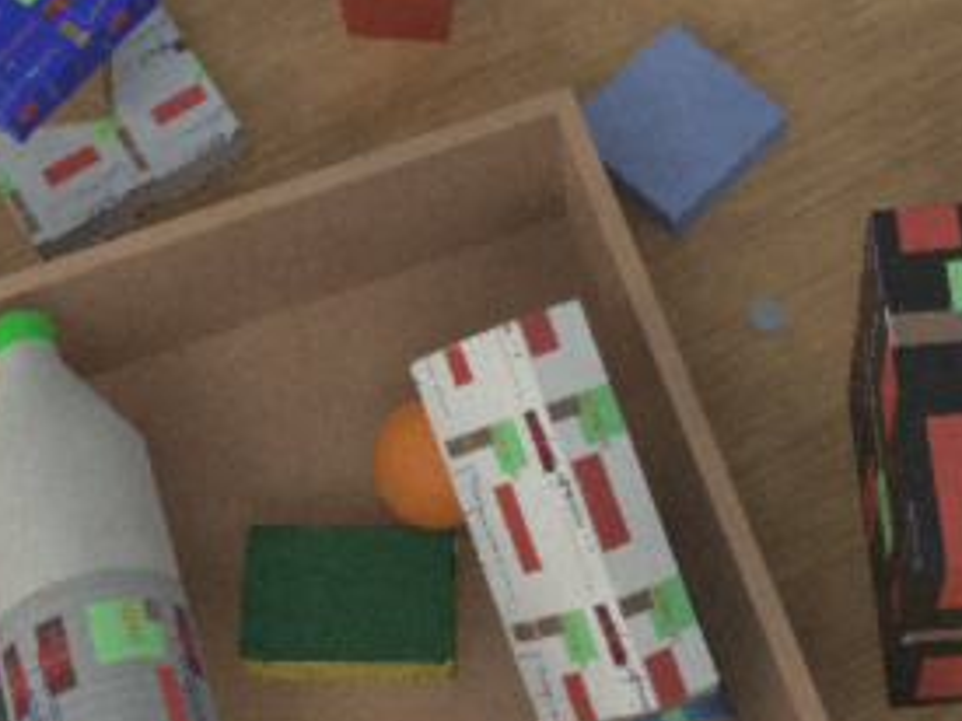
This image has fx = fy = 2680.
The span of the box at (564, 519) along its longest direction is 18 centimetres.
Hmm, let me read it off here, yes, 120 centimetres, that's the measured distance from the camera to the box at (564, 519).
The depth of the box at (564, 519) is 120 centimetres.
